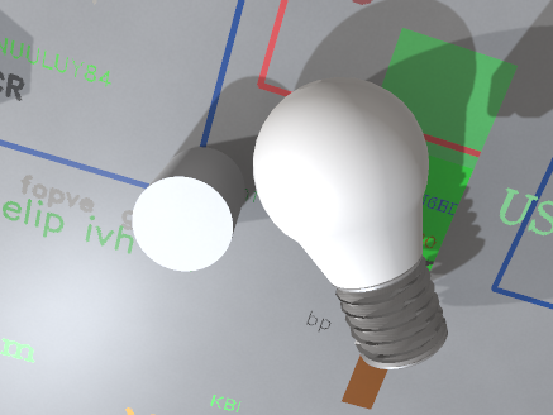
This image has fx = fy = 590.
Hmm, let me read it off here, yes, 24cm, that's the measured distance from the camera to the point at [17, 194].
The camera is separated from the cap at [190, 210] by 19cm.
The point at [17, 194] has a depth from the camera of 24cm.
